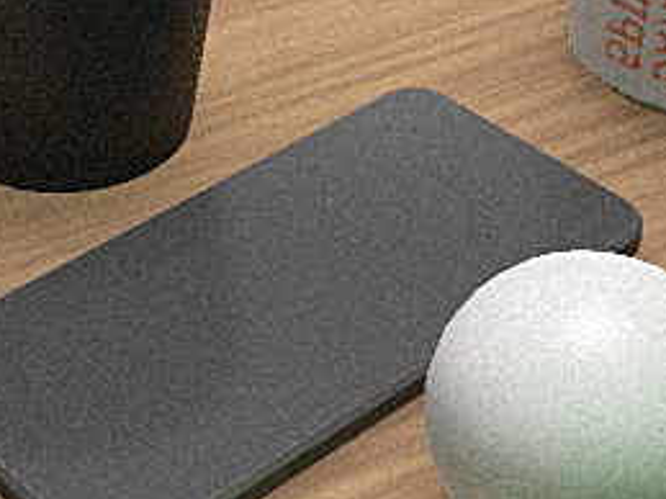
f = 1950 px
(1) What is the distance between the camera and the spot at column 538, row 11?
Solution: 0.508 metres.
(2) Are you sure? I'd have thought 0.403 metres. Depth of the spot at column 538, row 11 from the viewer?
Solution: 0.508 metres.
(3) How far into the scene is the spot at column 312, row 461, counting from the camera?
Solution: 0.373 metres.
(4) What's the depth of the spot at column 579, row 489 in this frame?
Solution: 0.323 metres.
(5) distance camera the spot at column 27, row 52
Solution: 0.409 metres.
